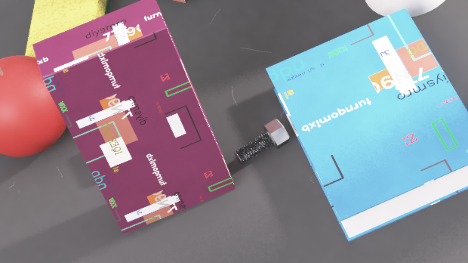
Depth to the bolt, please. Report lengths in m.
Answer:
1.36
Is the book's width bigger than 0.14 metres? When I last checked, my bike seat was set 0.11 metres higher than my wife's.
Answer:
No.
